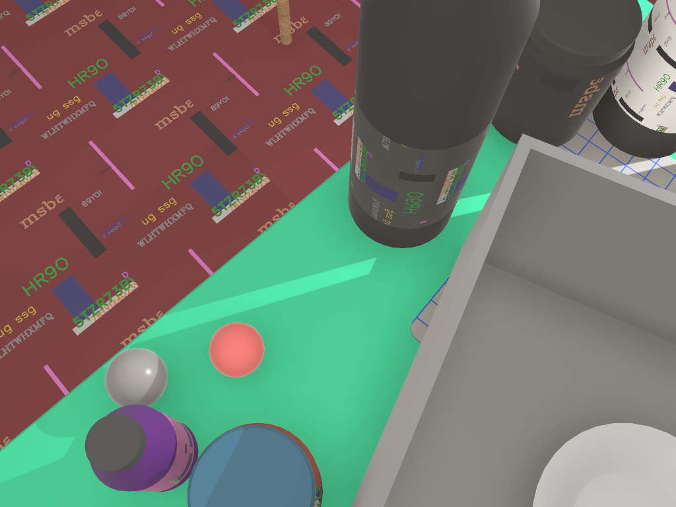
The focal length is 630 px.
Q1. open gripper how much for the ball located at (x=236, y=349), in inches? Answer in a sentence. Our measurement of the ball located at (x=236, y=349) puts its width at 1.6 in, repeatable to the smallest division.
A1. It's 1.6 in, as stated.

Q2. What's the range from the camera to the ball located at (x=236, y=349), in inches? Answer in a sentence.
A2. It's 18.4 in away.

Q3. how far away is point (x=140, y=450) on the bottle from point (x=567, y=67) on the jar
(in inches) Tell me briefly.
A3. Straight line: 15.7 in.

